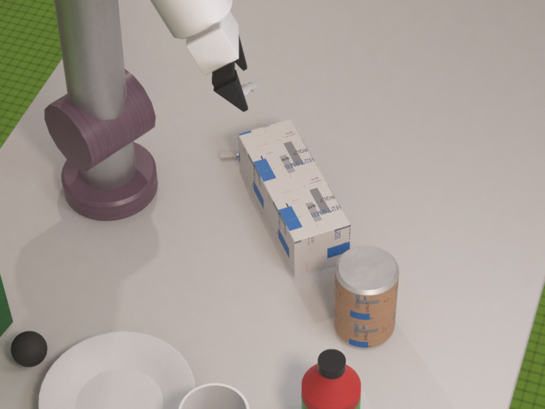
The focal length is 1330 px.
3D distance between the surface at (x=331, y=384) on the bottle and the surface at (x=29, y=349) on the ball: 38 cm
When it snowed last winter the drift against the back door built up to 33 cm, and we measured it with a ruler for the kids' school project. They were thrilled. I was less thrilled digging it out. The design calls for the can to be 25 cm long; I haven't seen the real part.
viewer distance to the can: 151 cm
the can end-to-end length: 13 cm
